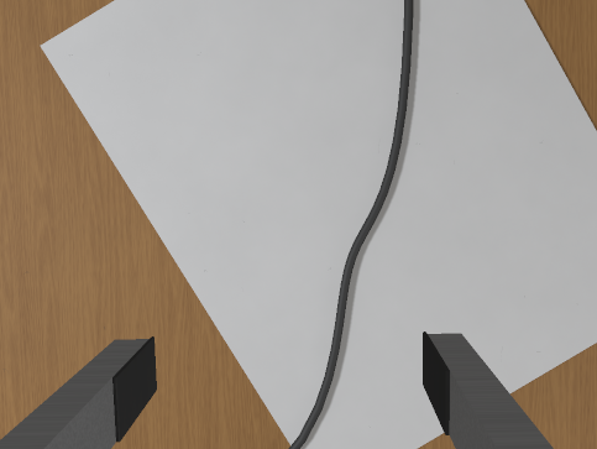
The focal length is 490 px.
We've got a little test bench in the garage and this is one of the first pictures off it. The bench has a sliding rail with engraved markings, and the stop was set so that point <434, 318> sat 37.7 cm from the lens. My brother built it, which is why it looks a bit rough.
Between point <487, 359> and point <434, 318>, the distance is 5.3 cm.
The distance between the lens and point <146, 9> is 36.1 cm.
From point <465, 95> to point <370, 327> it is 19.1 cm.
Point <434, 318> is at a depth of 37.7 cm.
